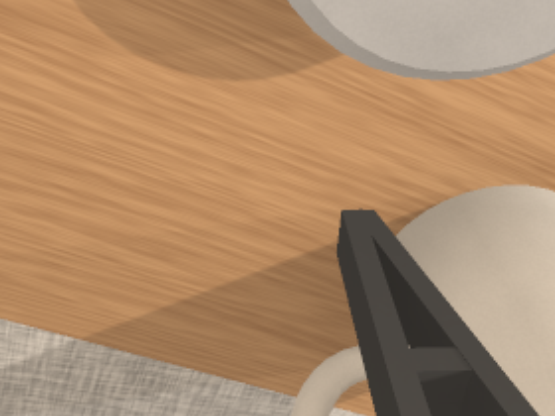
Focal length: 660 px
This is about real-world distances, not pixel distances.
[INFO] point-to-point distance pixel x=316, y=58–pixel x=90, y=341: 12.4 centimetres.
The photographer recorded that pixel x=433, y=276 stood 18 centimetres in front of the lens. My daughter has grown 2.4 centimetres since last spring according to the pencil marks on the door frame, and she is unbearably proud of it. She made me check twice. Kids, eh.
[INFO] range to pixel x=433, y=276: 18 centimetres.
